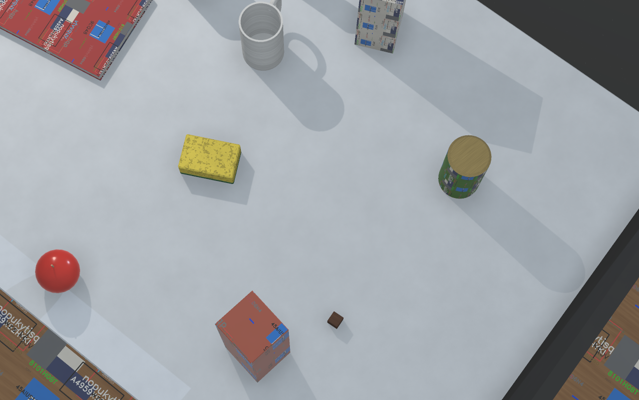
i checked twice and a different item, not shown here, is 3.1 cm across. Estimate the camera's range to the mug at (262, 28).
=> 176 cm
